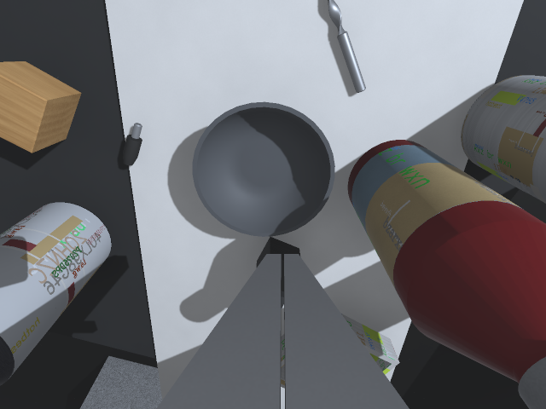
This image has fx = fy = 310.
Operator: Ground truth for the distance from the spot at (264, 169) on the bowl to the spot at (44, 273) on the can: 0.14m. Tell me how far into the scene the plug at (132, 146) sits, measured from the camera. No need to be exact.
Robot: About 0.2m
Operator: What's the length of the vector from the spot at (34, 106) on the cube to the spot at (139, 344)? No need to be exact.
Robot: About 0.22m
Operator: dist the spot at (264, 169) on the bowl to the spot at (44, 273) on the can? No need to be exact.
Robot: 0.14m
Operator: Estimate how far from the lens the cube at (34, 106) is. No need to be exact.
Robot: About 0.17m
